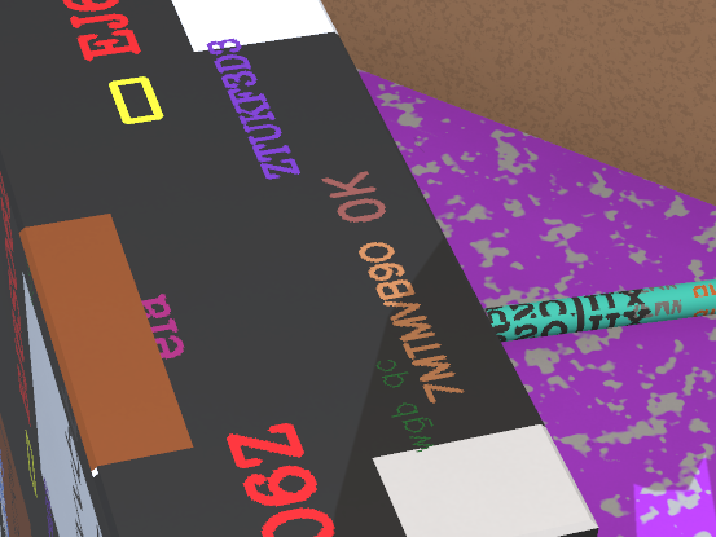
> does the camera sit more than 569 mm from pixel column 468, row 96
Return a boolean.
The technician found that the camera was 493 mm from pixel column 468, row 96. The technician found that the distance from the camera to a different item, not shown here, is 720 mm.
False.
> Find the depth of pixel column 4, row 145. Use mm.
224 mm.
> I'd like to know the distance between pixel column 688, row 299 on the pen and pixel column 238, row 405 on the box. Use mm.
255 mm.
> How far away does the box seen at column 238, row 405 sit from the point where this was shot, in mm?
196 mm.
